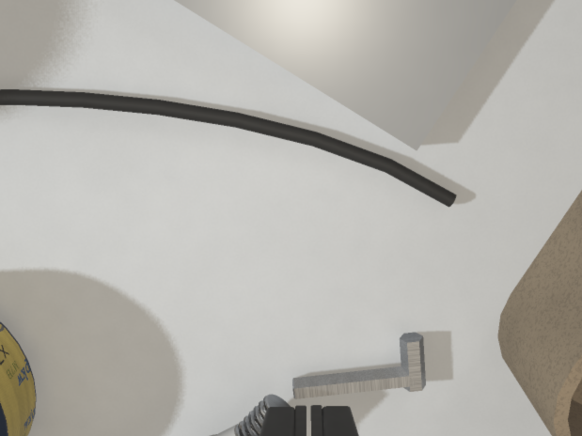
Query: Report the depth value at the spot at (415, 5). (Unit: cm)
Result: 21.2
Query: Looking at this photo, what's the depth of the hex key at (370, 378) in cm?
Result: 25.1
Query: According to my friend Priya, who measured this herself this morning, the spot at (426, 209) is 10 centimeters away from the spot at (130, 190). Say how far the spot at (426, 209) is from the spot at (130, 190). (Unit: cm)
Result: 10
